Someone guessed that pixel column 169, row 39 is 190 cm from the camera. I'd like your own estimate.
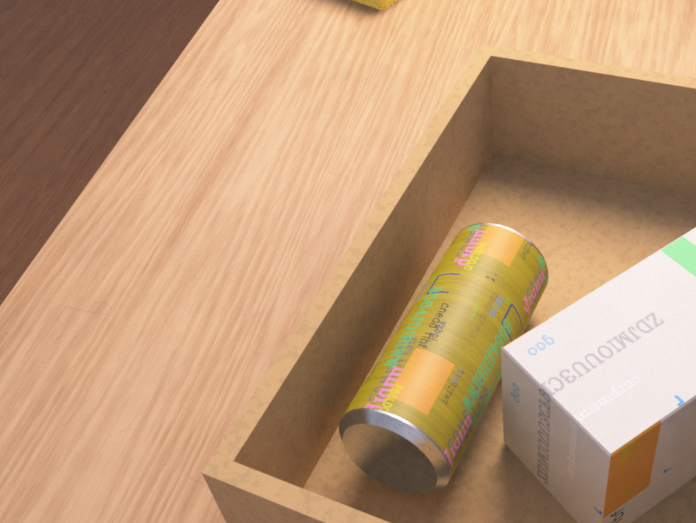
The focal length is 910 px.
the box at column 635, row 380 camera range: 35 cm.
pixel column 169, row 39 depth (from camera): 194 cm.
